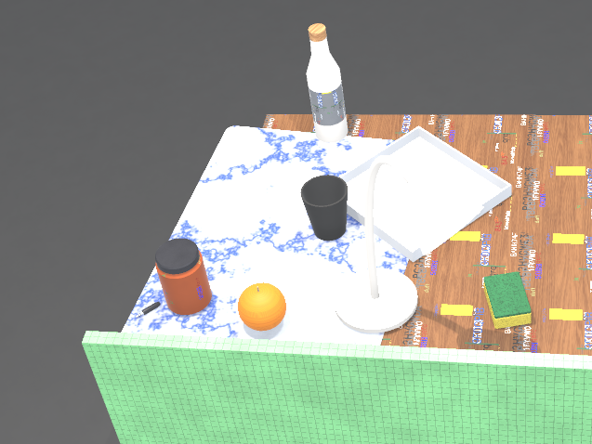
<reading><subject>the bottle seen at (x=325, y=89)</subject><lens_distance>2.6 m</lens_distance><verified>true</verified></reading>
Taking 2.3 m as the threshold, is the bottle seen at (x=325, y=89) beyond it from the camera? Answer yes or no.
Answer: yes
